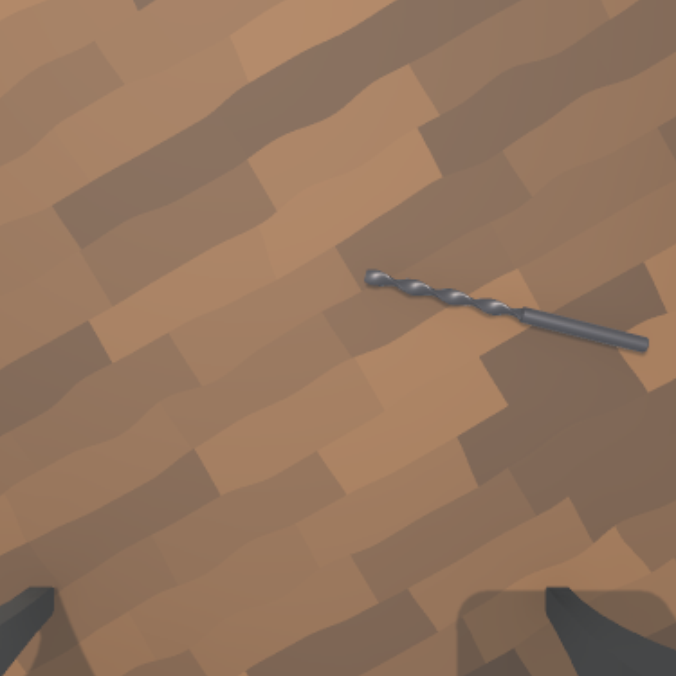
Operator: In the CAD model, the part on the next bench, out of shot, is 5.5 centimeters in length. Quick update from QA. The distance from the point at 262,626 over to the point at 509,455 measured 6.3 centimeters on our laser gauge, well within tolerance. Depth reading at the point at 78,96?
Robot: 16.6 centimeters.
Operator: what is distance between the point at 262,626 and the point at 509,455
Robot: 6.3 centimeters.
